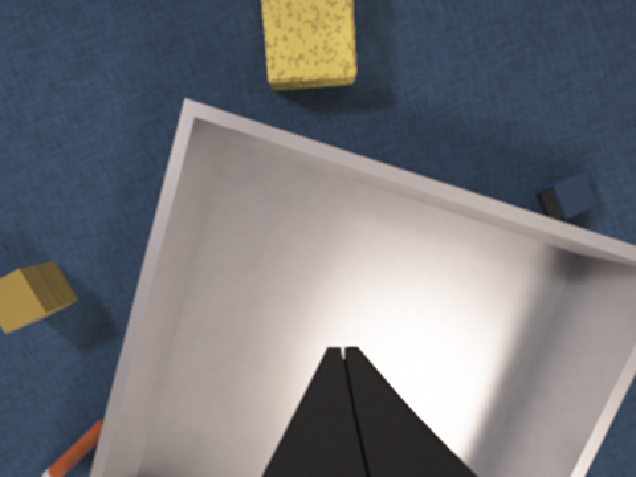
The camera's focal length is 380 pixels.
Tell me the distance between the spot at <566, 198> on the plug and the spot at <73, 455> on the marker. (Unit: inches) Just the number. 16.7
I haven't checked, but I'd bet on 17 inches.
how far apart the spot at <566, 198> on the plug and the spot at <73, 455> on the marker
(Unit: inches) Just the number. 16.7
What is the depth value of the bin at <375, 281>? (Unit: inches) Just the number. 11.2
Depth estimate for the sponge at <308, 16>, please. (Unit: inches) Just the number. 9.7
